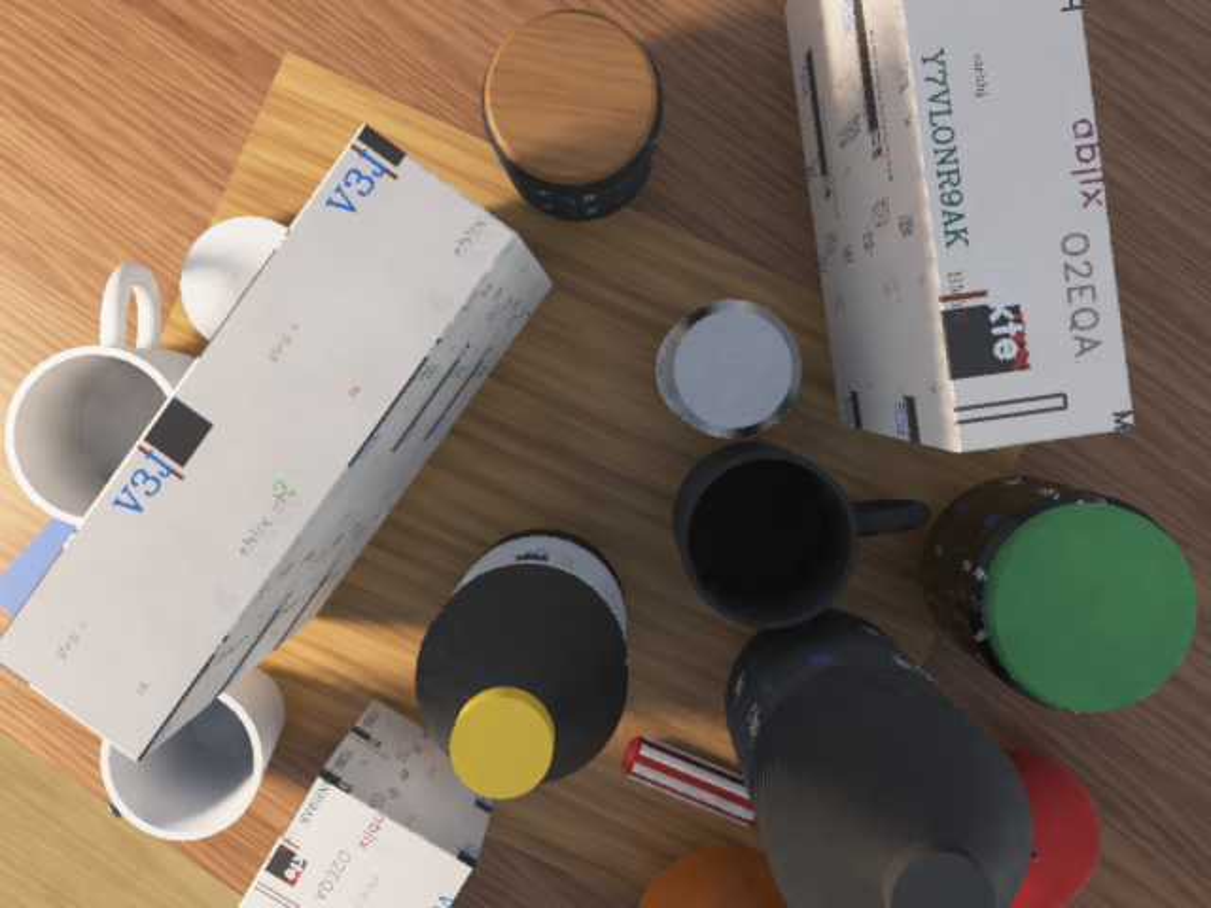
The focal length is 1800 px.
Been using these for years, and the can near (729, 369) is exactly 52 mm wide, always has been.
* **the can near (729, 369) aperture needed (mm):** 52
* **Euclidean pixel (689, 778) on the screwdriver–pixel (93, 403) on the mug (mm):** 320
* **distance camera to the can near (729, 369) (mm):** 690
